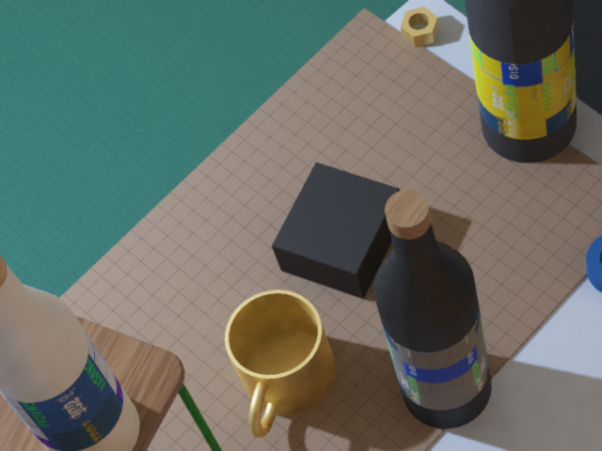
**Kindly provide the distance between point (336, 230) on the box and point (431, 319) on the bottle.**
24.1 centimeters

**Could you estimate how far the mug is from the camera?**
138.5 centimeters

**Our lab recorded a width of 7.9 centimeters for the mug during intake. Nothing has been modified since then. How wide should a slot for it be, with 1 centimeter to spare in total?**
8.9 centimeters

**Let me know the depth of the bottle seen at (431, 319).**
116.2 centimeters

